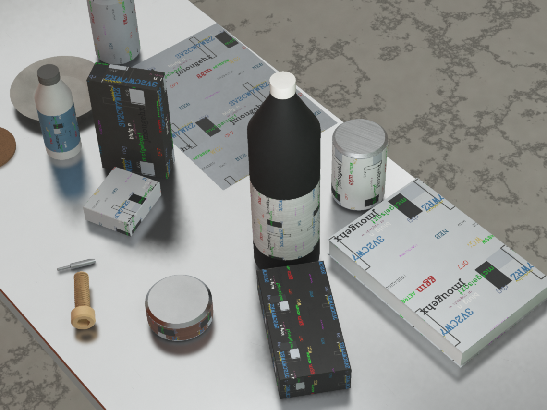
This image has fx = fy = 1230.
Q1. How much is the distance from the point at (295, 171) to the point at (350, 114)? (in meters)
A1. 1.72 m.

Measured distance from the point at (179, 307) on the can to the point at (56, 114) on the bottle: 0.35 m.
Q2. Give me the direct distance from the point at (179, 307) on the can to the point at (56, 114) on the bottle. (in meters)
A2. 0.35 m.

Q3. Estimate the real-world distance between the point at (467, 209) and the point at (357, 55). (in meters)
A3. 0.6 m.

